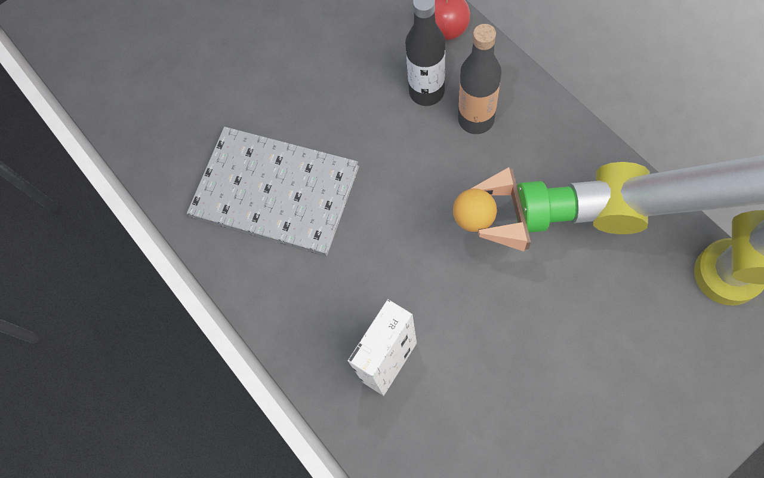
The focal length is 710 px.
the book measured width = 164 mm.
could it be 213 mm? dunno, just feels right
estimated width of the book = 164 mm.
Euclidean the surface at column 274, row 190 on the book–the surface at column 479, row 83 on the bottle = 364 mm.
